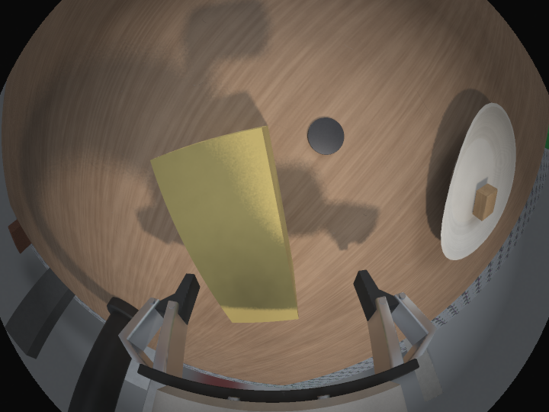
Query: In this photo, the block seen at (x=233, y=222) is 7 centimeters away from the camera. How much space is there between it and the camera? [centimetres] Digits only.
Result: 7
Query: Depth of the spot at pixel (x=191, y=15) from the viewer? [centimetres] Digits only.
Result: 6.4
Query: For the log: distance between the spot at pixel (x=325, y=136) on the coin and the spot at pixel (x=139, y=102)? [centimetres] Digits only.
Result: 12.7
